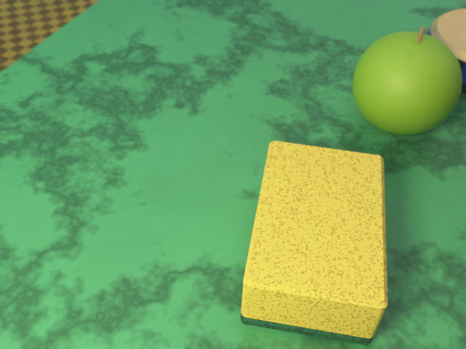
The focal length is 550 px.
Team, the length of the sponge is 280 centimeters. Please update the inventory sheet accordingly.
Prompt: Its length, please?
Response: That 280 centimeters doesn't fit this picture. I'd estimate 10.7 centimeters.

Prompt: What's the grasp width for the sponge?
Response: 6.6 centimeters

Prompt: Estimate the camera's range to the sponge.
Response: 26.8 centimeters

